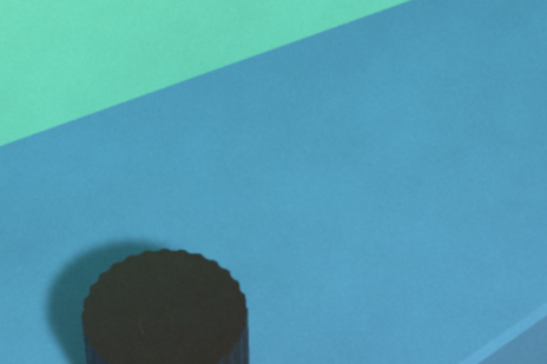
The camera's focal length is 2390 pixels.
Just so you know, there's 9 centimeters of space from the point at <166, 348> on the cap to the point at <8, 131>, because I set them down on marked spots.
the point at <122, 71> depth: 56 centimeters.
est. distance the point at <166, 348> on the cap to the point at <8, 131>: 9 centimeters.
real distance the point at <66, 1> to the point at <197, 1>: 3 centimeters.
